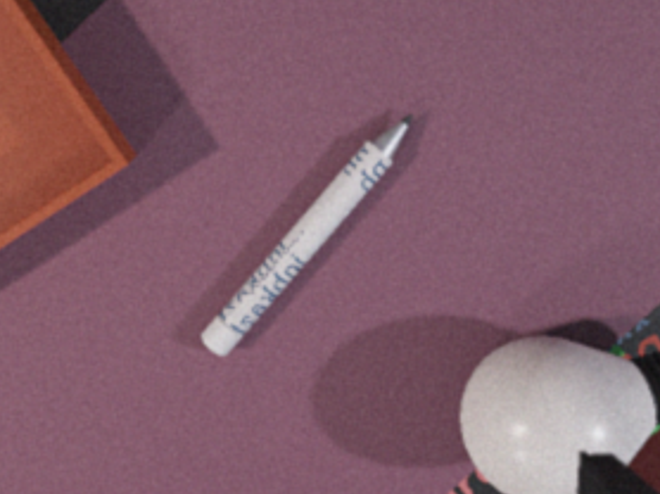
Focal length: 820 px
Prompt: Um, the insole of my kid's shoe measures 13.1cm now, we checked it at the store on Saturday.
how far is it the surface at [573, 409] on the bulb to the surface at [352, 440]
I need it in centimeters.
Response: The straight-line distance between the surface at [573, 409] on the bulb and the surface at [352, 440] is 9cm.

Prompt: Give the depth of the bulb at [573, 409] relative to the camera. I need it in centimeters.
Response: The camera is separated from the bulb at [573, 409] by 26.8cm.

